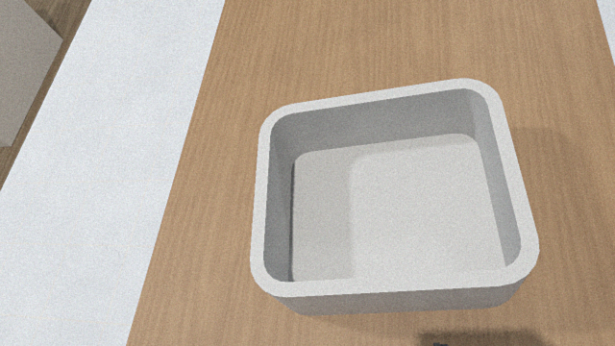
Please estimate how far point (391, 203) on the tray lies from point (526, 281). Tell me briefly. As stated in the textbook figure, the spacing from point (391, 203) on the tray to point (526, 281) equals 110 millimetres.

110 millimetres, as you mentioned.

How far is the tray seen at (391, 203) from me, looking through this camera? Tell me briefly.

The depth is 347 millimetres.

